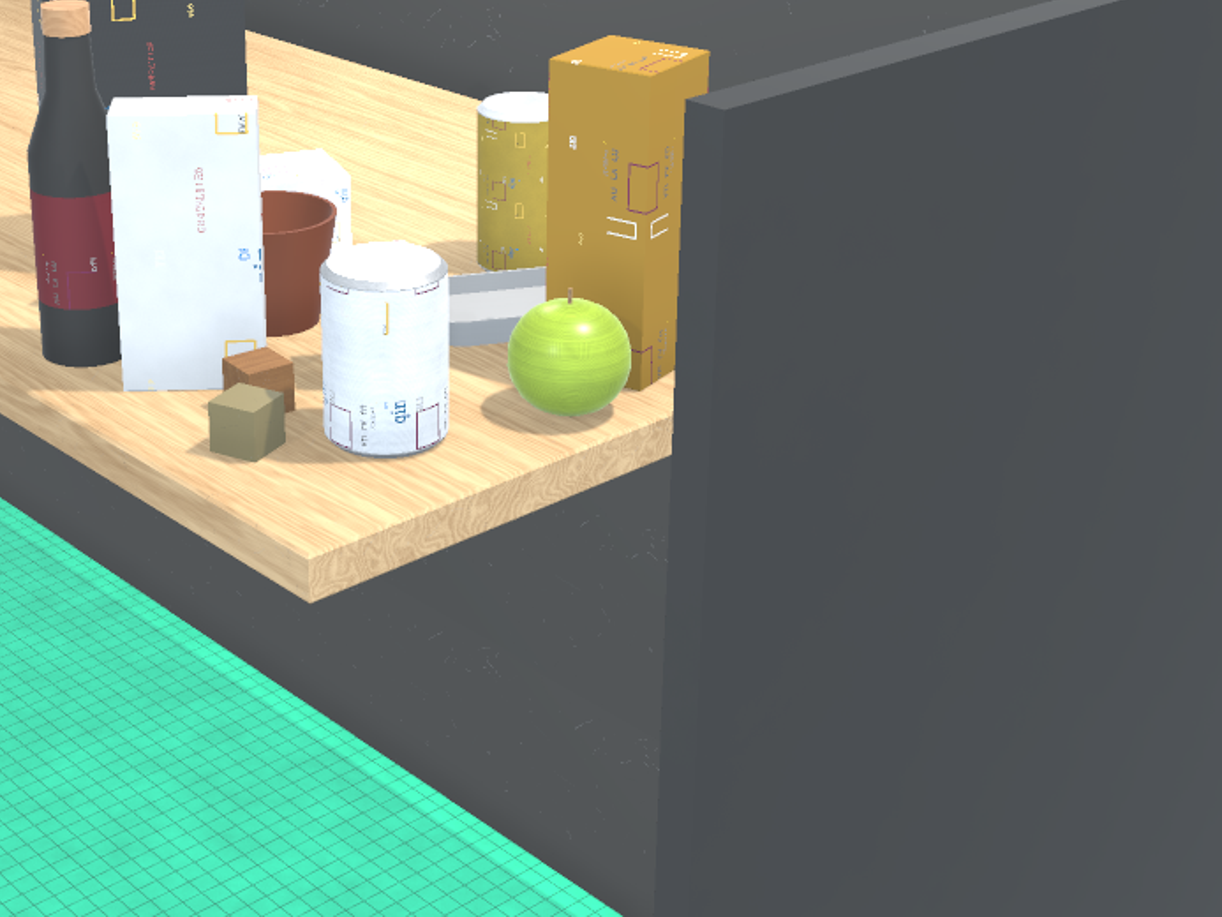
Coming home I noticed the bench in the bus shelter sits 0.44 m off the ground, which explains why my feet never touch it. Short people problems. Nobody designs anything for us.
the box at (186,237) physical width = 0.09 m
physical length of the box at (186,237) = 0.18 m
